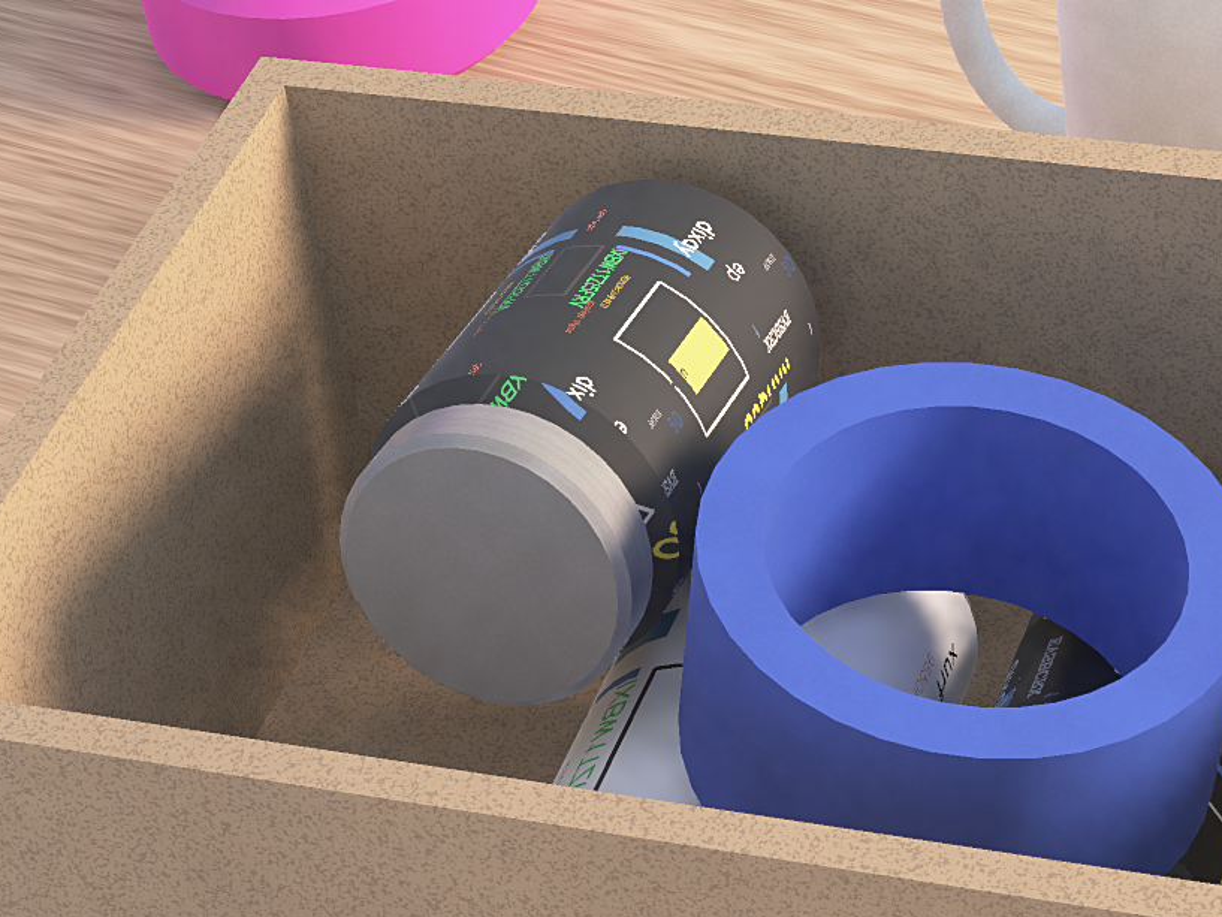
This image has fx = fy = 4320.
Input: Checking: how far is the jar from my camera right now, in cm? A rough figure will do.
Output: 78
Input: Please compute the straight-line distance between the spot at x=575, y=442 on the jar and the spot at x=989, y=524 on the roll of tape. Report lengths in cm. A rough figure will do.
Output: 8
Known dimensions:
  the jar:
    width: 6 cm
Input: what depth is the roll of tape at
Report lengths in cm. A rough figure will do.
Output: 83
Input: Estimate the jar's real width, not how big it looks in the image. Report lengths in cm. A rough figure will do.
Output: 6
